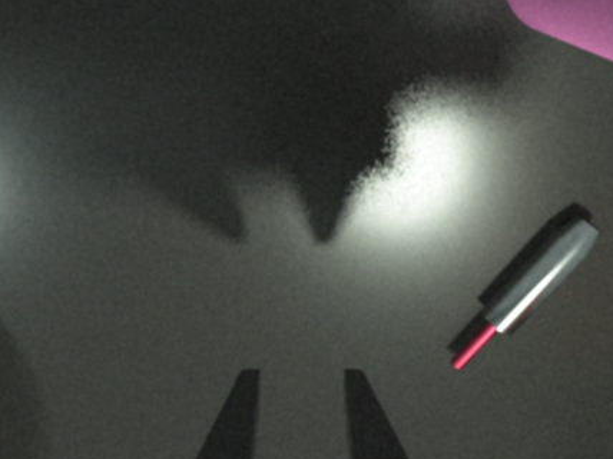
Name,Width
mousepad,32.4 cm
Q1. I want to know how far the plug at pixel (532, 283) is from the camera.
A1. I'd say 16.7 cm.

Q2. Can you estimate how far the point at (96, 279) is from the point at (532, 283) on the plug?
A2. Around 12 cm.

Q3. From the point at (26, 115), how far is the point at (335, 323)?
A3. Around 10.2 cm, point to point.

